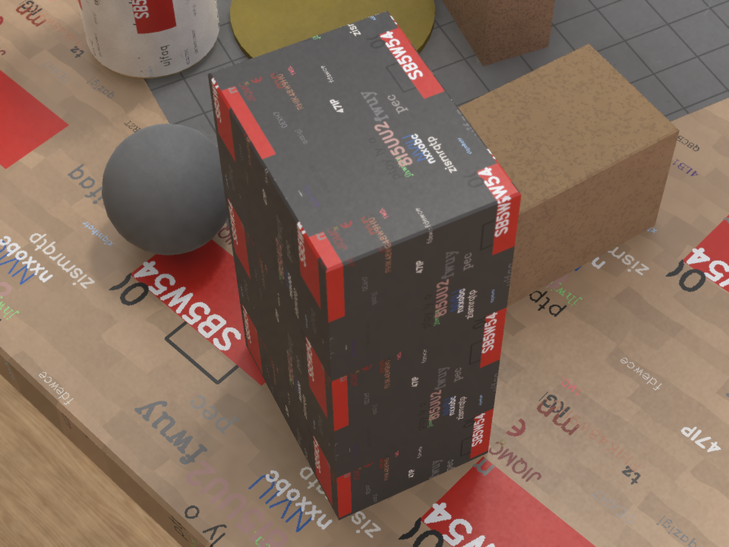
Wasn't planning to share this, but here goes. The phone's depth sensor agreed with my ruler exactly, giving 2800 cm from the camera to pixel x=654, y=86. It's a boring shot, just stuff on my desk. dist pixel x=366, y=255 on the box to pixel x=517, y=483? ~17.4 cm
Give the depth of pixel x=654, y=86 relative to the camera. It looks closer to 67.4 cm, so I'd double-check that 2800 cm.
